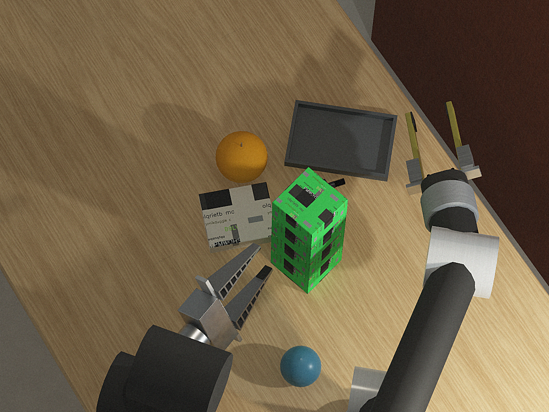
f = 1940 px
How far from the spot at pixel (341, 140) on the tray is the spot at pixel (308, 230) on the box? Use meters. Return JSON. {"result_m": 0.3}
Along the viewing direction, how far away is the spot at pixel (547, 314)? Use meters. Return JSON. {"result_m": 2.7}
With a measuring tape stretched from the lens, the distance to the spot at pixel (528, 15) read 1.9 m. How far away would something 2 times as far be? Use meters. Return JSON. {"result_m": 3.8}
